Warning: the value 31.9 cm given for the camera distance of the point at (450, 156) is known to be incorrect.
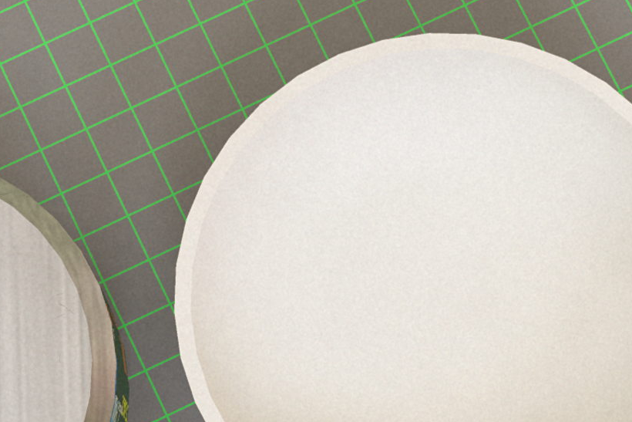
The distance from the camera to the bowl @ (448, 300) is 53.6 cm.
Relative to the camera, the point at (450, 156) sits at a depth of 54.1 cm.
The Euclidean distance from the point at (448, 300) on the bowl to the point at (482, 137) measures 3.2 cm.
